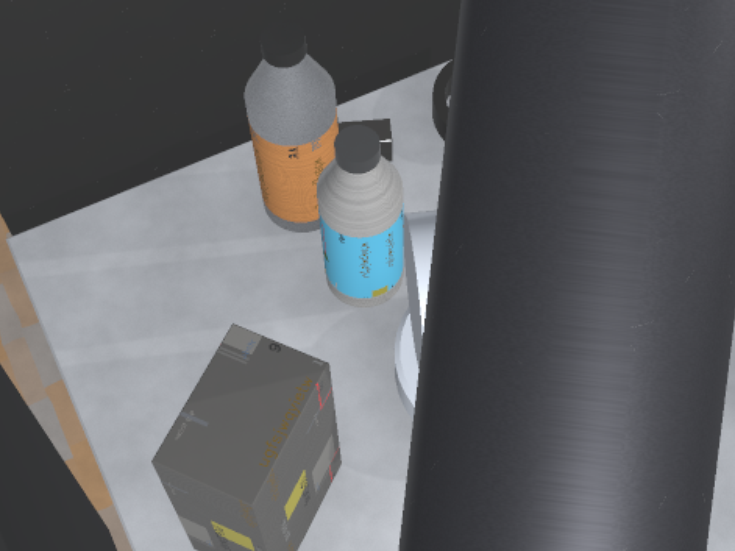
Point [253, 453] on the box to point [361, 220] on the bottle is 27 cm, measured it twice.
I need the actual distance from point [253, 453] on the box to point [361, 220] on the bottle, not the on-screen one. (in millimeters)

270 millimetres

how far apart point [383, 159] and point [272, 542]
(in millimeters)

356 millimetres

